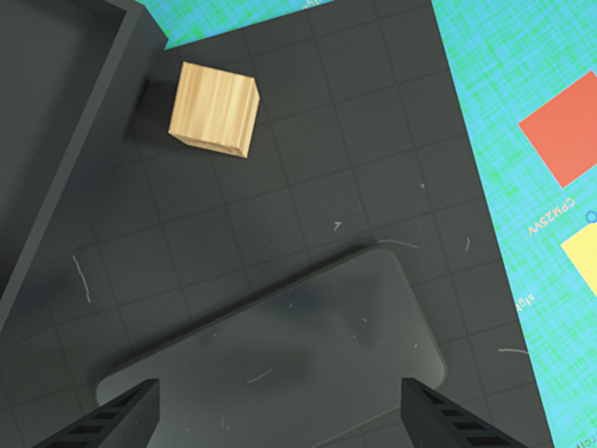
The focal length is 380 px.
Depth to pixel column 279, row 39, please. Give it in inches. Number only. 7
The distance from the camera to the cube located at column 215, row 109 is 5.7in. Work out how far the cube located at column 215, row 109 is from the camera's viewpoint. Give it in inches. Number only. 5.7
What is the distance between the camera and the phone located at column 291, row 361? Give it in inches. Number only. 6.6
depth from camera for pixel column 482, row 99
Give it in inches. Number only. 6.9
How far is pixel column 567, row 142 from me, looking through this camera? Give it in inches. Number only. 7
